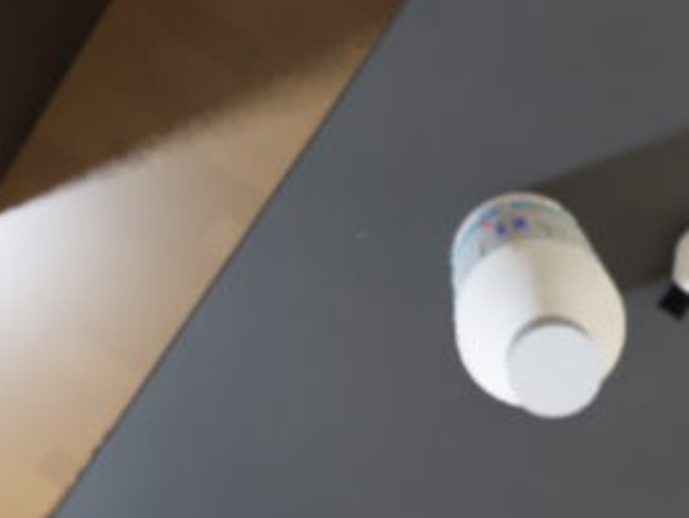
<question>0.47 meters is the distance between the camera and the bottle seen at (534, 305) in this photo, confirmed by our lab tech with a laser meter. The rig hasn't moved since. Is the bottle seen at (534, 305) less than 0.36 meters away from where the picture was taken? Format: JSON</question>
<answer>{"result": false}</answer>
